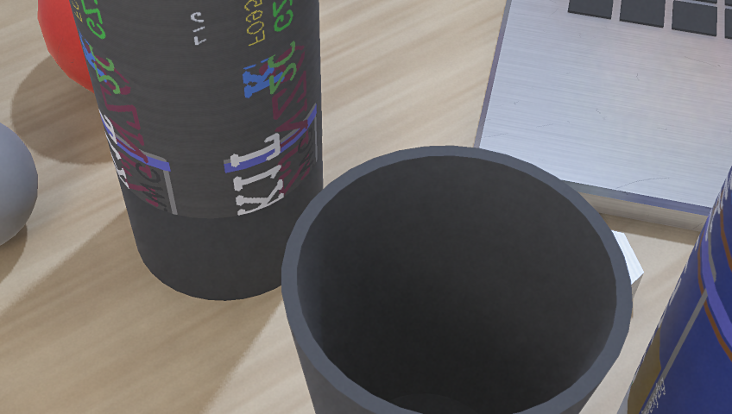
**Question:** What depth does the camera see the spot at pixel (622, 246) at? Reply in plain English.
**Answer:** Roughly 293 millimetres from the viewpoint.

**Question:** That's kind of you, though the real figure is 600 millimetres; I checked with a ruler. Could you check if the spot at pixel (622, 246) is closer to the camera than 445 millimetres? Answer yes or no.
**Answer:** No

